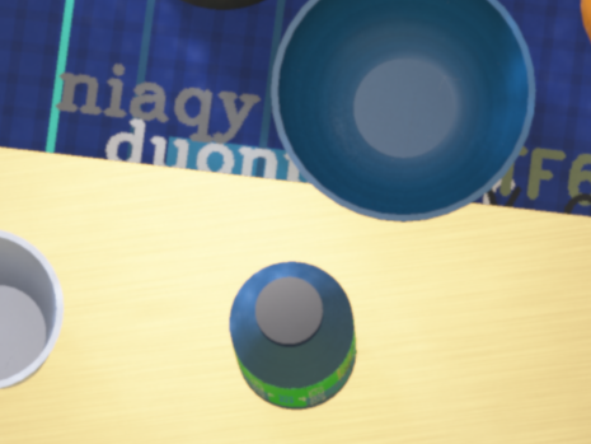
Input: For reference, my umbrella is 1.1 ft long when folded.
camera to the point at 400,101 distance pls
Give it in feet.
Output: About 8.2 ft
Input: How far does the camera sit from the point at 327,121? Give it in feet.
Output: About 8.2 ft
